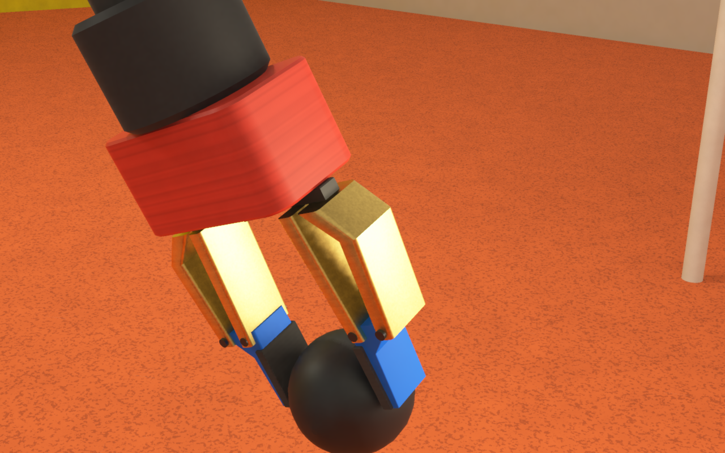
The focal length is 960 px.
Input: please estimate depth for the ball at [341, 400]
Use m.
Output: 0.4 m
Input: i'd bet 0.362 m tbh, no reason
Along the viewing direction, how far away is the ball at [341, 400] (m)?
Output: 0.4 m
